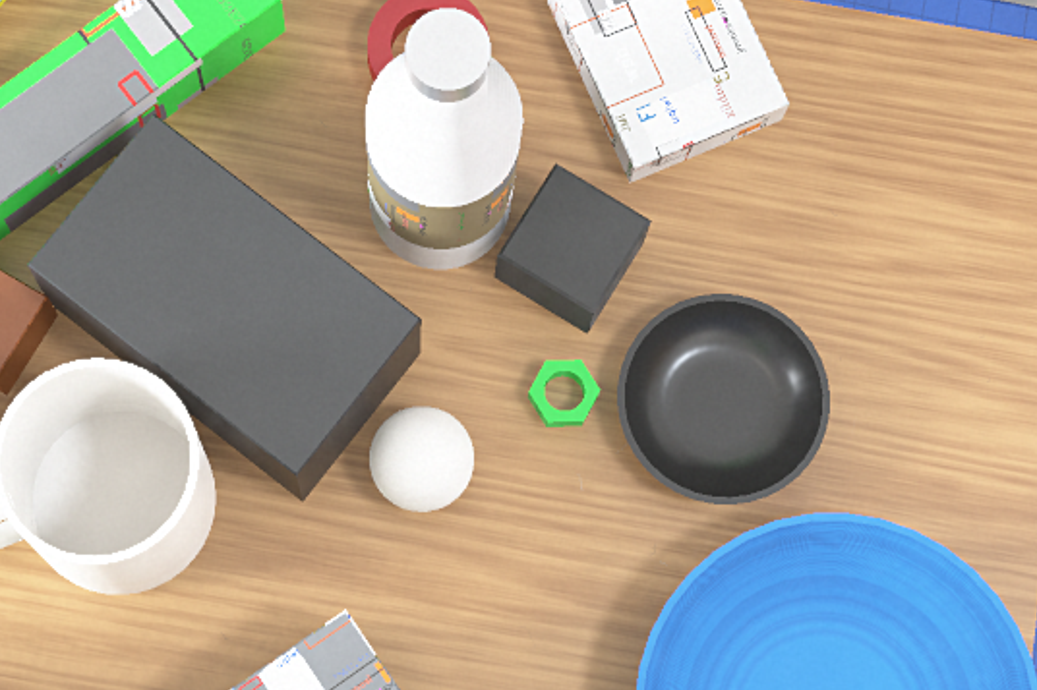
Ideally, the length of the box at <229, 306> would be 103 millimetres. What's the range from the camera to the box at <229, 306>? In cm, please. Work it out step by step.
Real size ≈ 14.5 cm
Edges: (85, 193), (370, 417)
Size in the image = √((370 − 85)² + (417 − 193)²) = 362 px
Focal length ≈ 3030 px
Distance from the camera = focal length × real size / size in the image = 3030 × 14.5 / 362 = 121.4 cm
